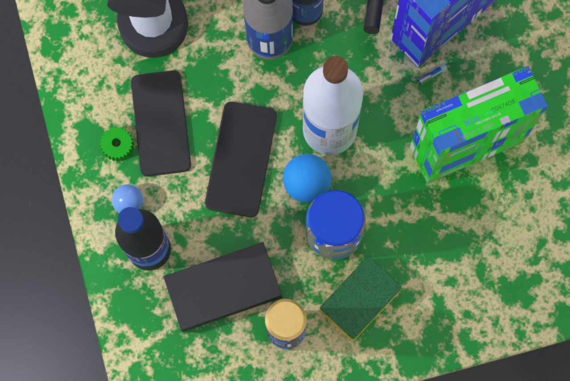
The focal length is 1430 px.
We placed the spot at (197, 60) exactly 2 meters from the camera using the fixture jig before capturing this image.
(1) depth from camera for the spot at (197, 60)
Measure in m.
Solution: 2 meters
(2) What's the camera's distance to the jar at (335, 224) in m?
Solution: 1.83 meters
